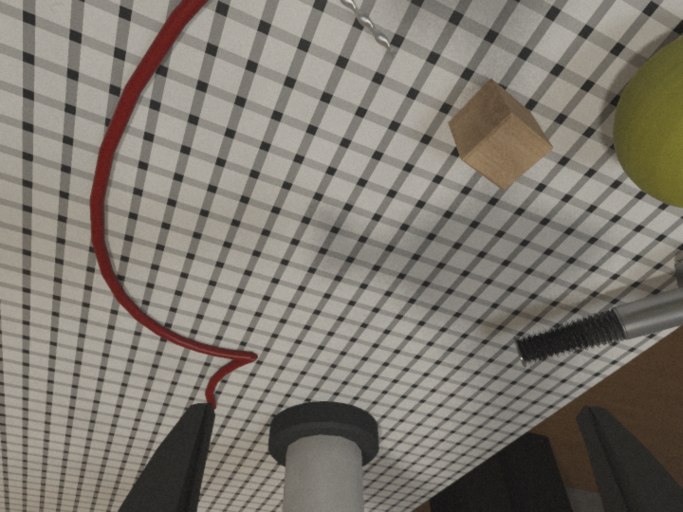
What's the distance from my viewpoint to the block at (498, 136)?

Estimated at 182 mm.

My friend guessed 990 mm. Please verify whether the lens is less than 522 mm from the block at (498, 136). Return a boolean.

True

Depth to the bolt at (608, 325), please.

Around 268 mm.

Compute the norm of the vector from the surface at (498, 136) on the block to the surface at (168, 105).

Somewhere around 137 mm.

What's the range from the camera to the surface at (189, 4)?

Somewhere near 174 mm.

